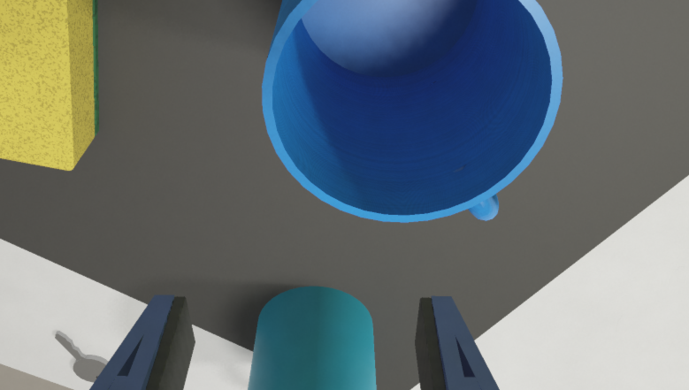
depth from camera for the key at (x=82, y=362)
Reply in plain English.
Measured from the camera, the key at (x=82, y=362) is 0.417 m away.

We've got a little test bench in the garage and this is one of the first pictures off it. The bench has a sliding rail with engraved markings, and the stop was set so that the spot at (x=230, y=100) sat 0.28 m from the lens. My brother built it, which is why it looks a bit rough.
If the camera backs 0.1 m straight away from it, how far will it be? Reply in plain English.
It works out to 0.38 m.

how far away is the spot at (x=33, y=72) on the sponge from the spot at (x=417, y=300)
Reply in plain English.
Taking depth into account, the spot at (x=33, y=72) on the sponge and the spot at (x=417, y=300) are 0.239 m apart.

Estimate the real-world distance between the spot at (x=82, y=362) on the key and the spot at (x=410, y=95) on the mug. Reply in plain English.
Measured in 3D, the distance from the spot at (x=82, y=362) on the key to the spot at (x=410, y=95) on the mug is 0.291 m.

